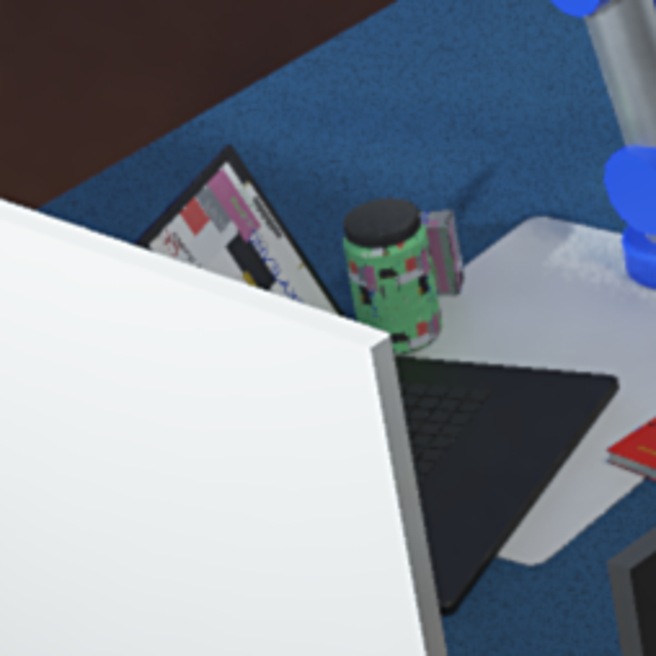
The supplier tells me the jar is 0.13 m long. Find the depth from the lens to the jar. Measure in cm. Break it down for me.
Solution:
Real size: about 13.0 cm (from the question)
Opposite edges: (378, 199), (404, 352)
Size in the image = sqrt((404 - 378)^2 + (352 - 199)^2) = 155 px
Focal length: about 4870 px
Depth = focal length * real size / size in the image = 4870 * 13.0 / 155 = 408.5 cm
